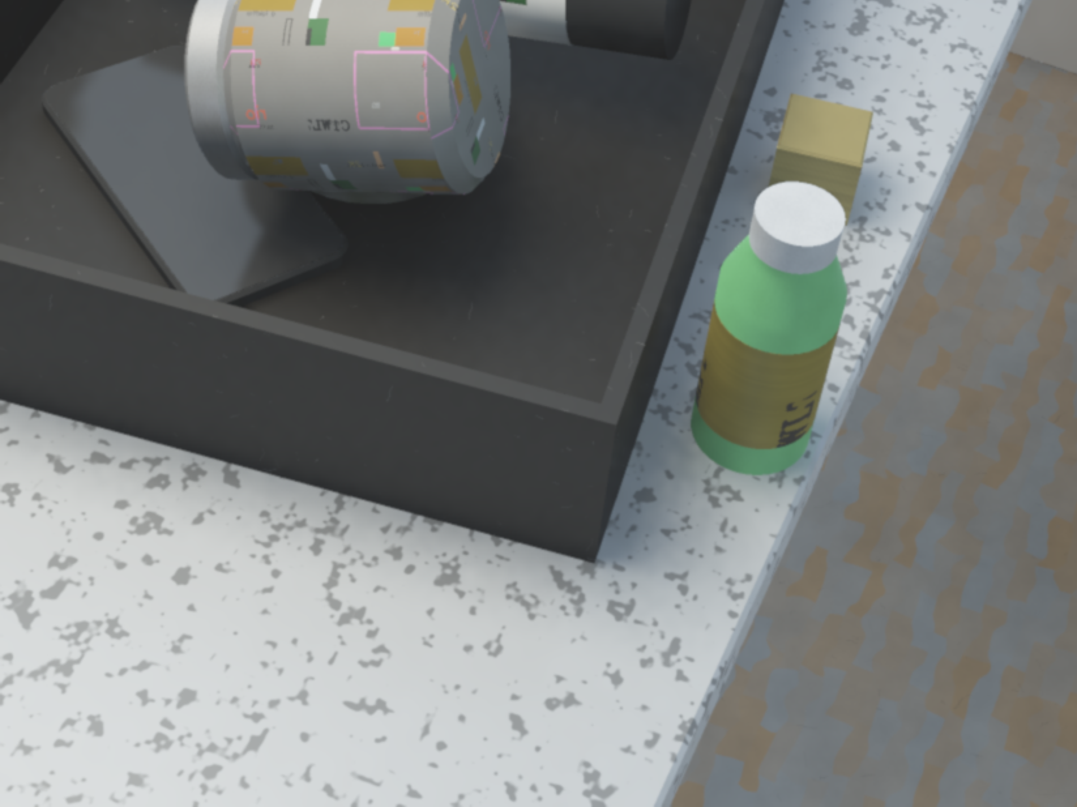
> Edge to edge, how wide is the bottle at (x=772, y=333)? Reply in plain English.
It's about 43mm across.
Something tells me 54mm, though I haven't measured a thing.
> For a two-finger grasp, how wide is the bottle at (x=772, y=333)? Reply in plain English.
I'd put it at 43mm.
